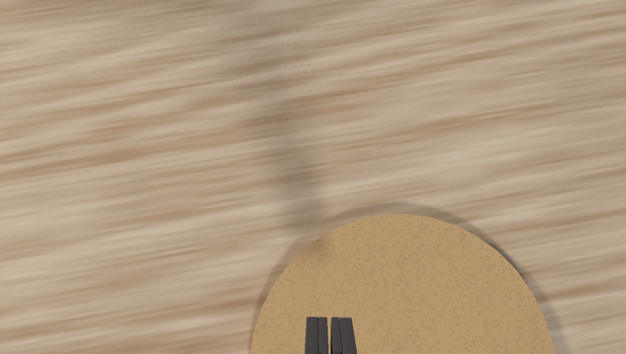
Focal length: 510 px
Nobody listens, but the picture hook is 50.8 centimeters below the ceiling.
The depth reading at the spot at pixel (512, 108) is 18.7 centimeters.
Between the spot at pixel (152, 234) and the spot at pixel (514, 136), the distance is 13.3 centimeters.
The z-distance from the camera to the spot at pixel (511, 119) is 18.6 centimeters.
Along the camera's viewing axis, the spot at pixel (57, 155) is 17.8 centimeters out.
